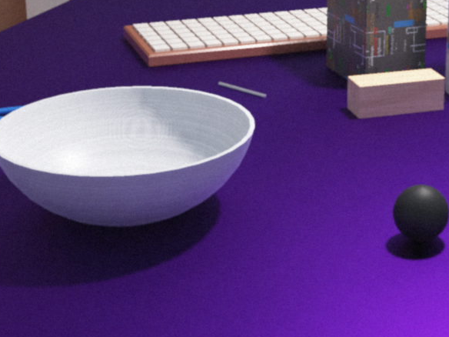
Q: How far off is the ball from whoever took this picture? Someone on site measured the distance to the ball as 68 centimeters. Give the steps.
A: Depth = 68.0 cm (given)
There's nothing to calculate: the depth is 68.0 cm.
